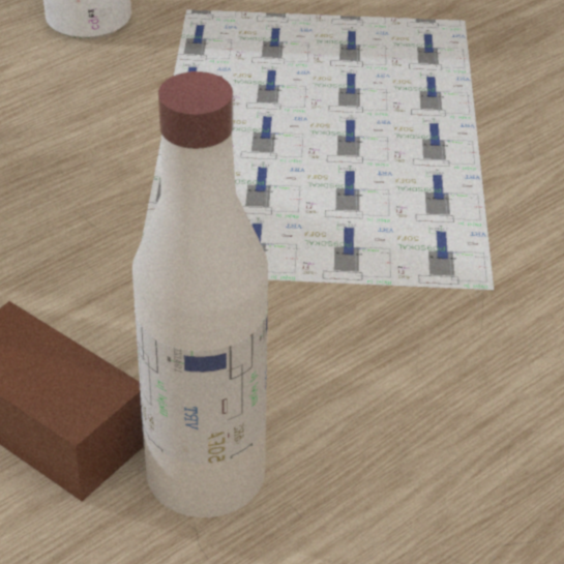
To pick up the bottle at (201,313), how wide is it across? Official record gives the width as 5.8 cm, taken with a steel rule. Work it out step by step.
Physical size = 5.8 cm (your figure)
Answer: 5.8 cm
